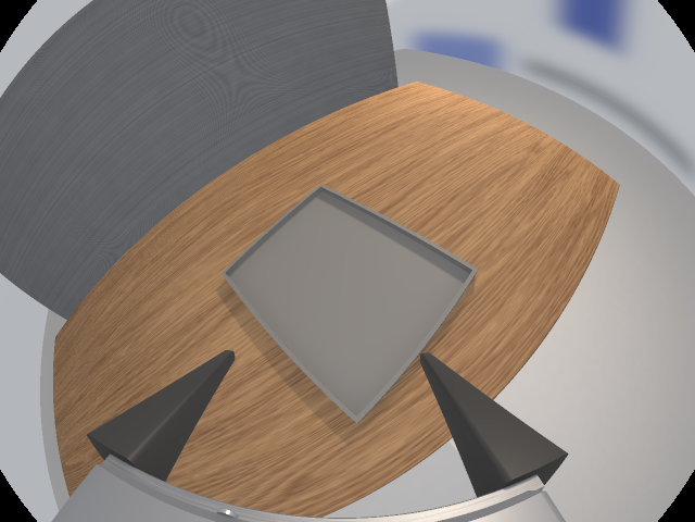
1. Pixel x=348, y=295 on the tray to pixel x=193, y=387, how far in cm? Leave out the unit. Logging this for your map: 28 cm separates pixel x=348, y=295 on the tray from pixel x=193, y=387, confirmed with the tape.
28
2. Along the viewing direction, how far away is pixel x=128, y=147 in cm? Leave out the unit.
52.3
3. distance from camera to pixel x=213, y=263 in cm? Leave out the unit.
47.9
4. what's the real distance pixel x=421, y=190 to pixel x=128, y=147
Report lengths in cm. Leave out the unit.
86.5
